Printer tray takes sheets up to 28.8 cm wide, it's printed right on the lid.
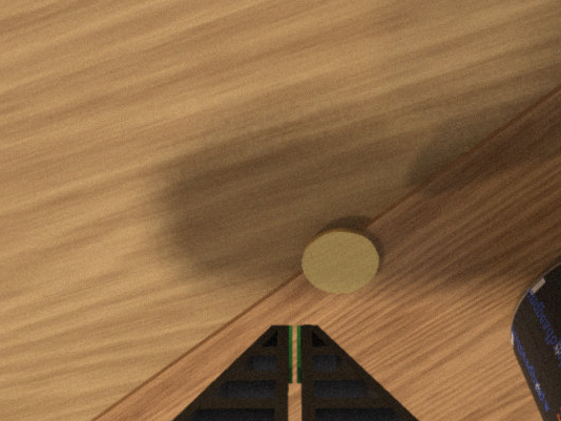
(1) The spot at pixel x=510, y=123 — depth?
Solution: About 17.9 cm.
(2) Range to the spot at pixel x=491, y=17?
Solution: About 16.4 cm.
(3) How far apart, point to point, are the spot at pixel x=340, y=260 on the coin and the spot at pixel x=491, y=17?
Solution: About 8.6 cm.
